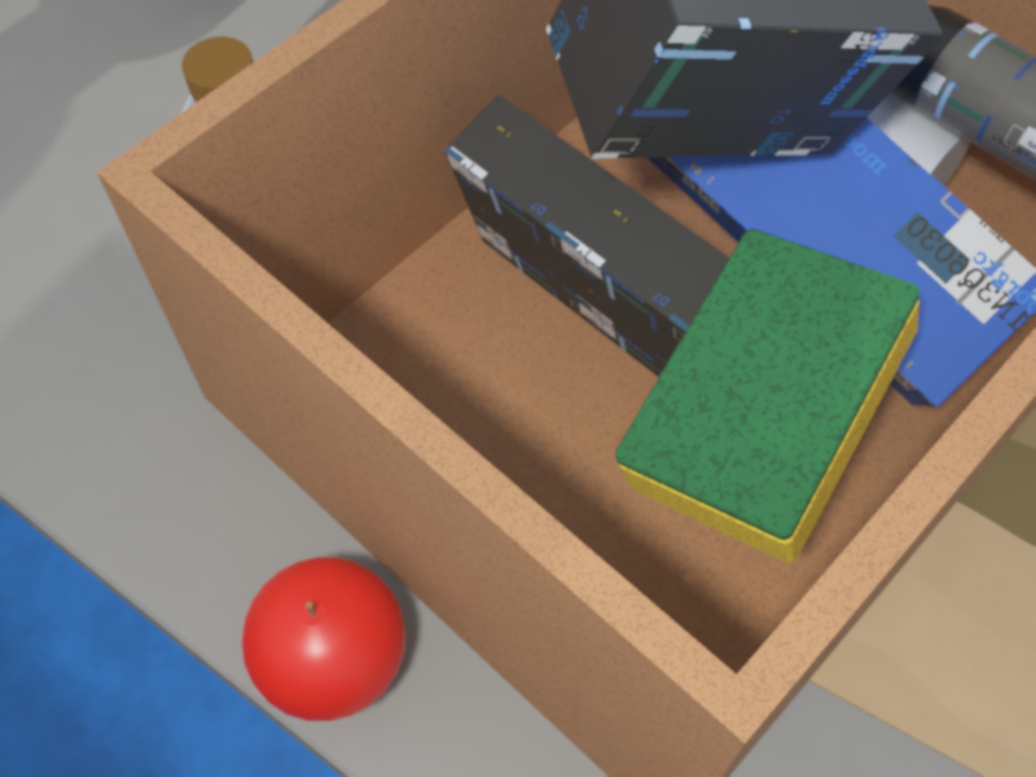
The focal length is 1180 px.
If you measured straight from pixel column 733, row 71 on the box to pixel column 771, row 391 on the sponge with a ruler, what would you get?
0.116 m.

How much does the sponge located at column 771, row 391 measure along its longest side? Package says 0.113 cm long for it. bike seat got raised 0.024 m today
About 0.113 m, going by the photo. Is 0.113 cm a typo?

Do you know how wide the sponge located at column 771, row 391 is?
0.075 m.

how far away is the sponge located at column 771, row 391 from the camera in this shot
0.434 m.

